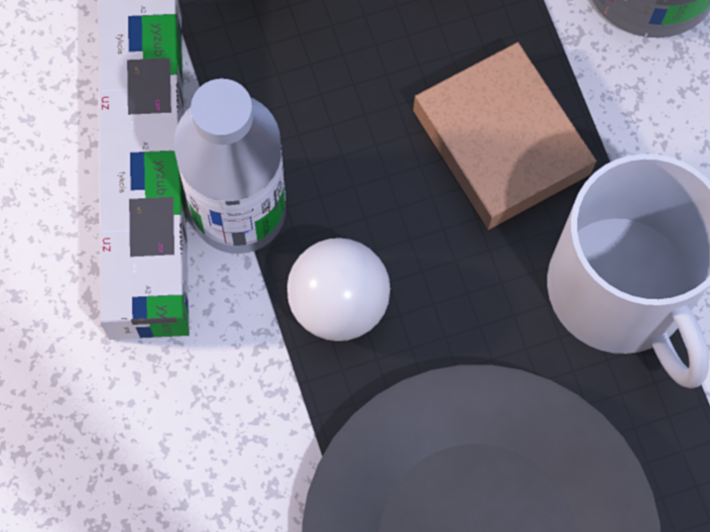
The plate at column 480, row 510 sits 87.3 cm from the camera.
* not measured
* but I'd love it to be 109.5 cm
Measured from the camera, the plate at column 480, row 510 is 87.3 cm away.
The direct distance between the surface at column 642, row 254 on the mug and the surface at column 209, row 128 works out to 27.8 cm.
